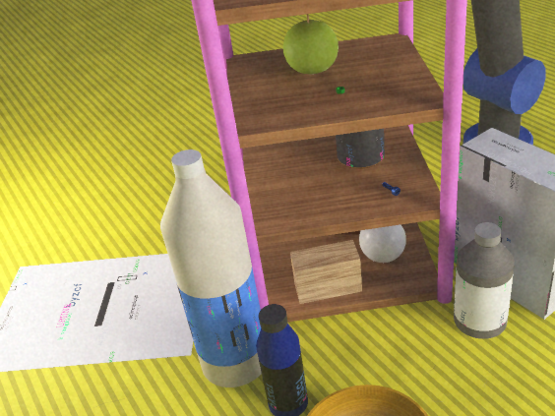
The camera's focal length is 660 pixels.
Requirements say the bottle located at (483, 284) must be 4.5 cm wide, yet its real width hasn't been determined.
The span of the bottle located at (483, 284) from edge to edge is 6.6 cm.
